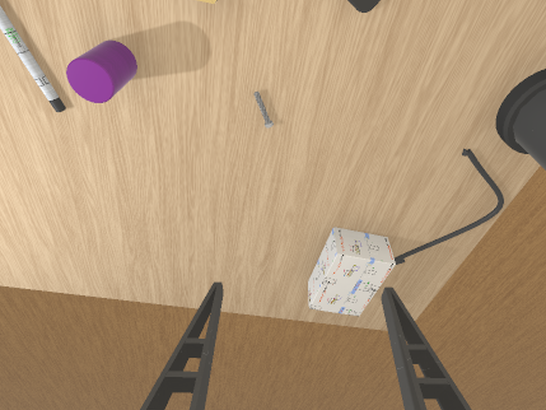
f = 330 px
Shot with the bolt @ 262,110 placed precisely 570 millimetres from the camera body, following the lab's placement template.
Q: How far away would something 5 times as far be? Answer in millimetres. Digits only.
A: 2850
